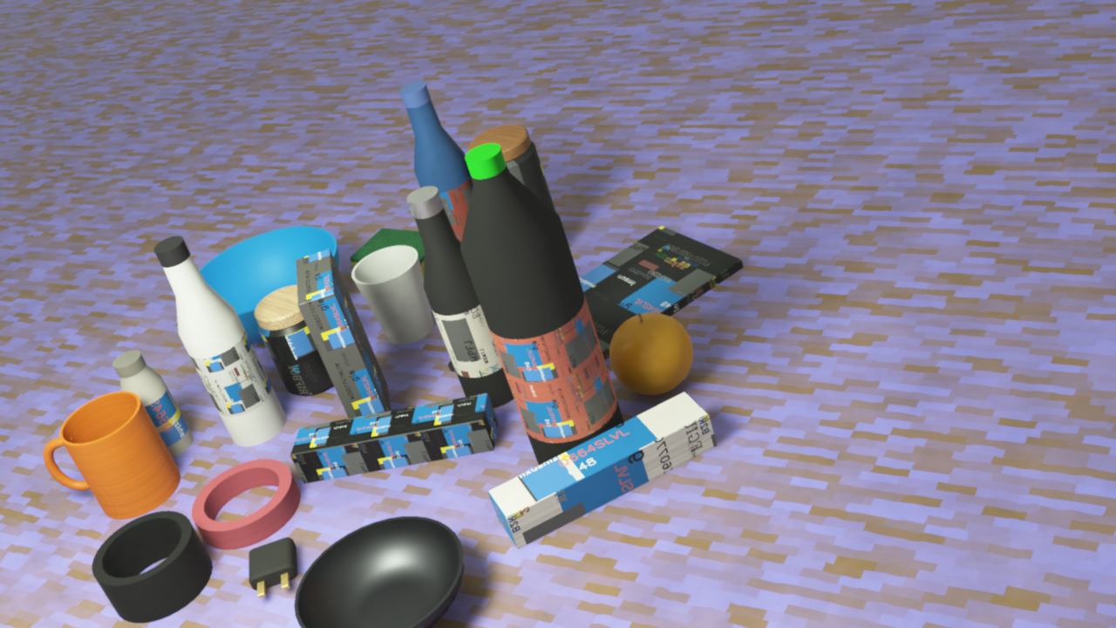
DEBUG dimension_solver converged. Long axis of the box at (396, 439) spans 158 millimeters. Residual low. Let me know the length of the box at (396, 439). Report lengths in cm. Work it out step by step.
True size = 15.8 cm, as given
So the length is 15.8 cm.
